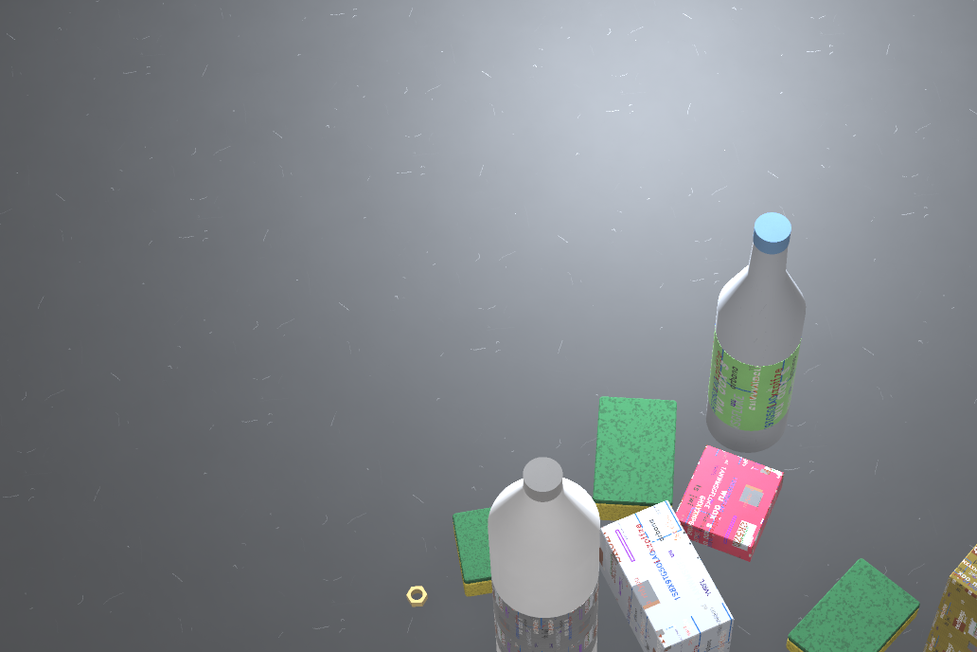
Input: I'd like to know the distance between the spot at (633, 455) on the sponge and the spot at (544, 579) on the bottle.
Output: 0.3 metres
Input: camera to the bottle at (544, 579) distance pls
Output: 1.6 metres
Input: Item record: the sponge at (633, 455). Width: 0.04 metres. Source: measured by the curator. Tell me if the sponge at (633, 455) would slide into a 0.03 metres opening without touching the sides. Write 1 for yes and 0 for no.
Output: 0
